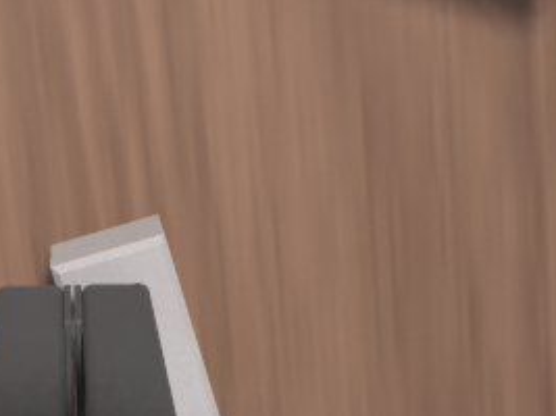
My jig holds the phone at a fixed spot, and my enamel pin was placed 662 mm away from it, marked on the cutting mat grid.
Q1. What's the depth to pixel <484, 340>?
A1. The camera is 219 mm from pixel <484, 340>.

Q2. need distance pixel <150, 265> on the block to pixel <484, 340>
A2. The distance is about 81 mm.

